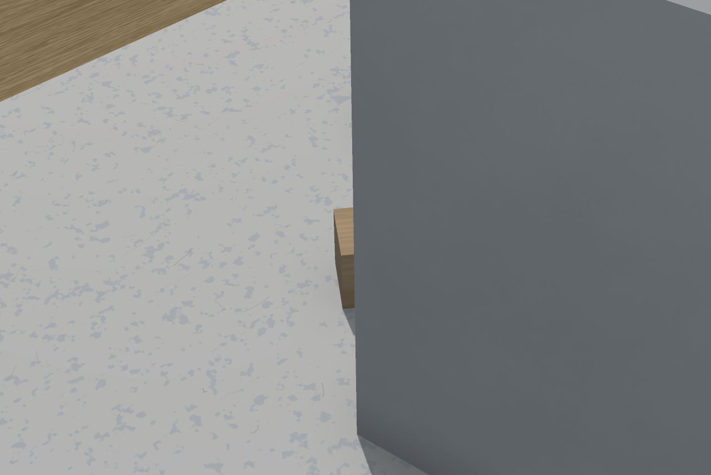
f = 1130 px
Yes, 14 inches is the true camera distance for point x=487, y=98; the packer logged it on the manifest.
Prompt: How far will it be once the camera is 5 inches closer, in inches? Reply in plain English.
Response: It works out to 9 inches.

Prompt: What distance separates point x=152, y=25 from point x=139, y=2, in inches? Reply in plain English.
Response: It comes to 3 inches.

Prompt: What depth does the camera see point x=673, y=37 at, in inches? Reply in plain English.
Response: 12 inches from the camera.

